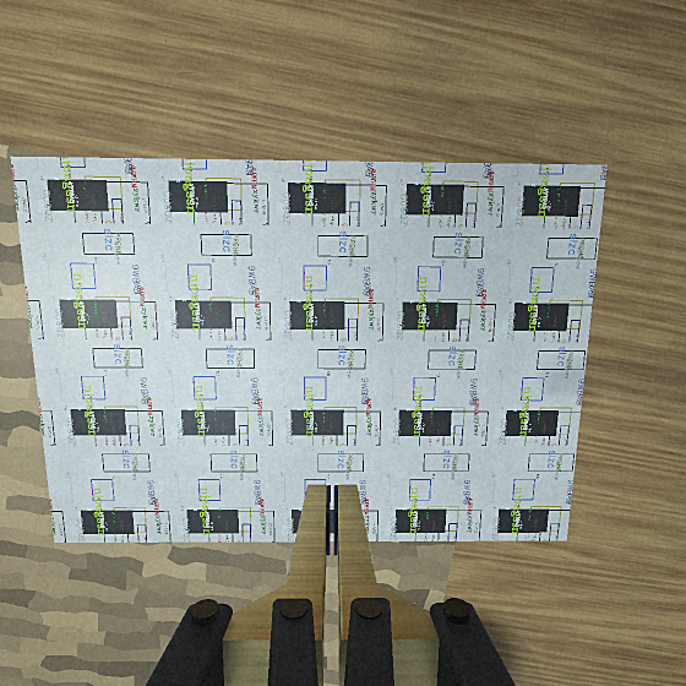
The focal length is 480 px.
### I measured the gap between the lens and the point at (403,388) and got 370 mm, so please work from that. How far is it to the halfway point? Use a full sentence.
That would be 185 mm.

